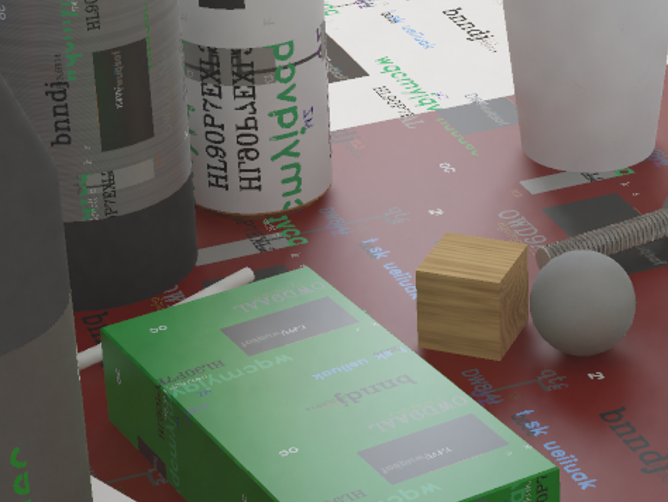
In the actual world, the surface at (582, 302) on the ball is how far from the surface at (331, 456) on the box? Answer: 5.8 inches
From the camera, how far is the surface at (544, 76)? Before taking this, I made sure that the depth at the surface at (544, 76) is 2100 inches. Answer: It looks closer to 41 inches, so I'd double-check that 2100 inches.
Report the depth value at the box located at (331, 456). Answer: 31.1 inches
